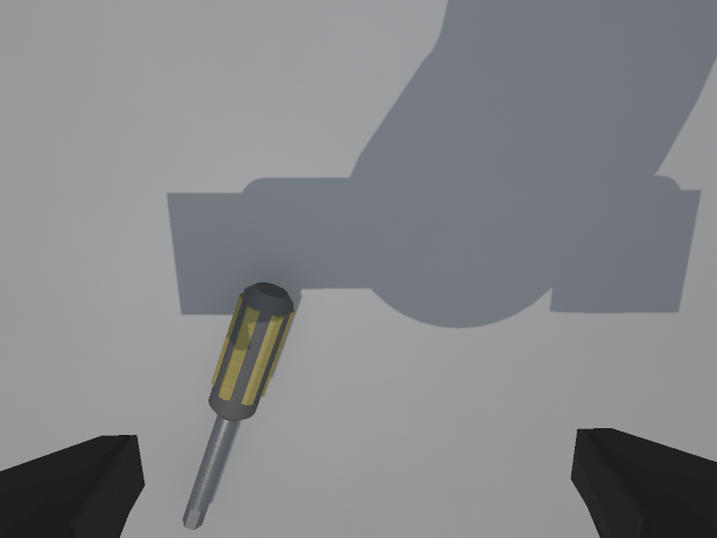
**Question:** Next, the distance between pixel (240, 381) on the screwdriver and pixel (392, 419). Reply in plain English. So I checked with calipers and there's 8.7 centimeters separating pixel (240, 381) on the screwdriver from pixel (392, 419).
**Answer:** The answer is 8.7 centimeters.

